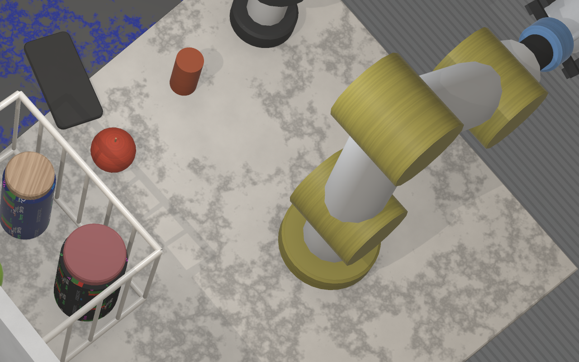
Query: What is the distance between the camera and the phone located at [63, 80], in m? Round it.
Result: 2.4 m.
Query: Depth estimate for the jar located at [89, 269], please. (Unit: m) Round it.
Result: 2.1 m.
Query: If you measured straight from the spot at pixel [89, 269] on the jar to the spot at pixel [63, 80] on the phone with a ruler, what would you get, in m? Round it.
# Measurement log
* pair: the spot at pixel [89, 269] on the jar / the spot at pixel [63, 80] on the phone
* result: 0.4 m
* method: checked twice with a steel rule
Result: 0.4 m.
